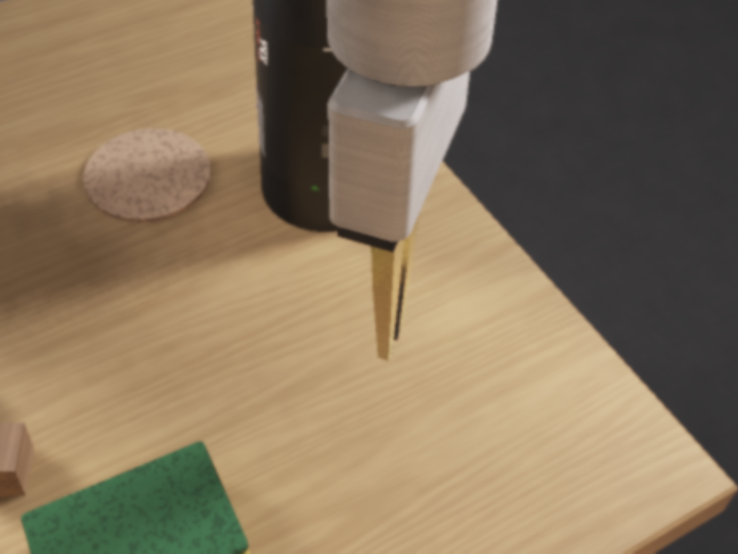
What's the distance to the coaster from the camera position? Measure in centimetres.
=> 68 cm.
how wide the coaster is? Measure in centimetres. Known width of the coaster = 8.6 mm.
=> About 8.6 cm, going by the photo. Is 8.6 mm a typo?
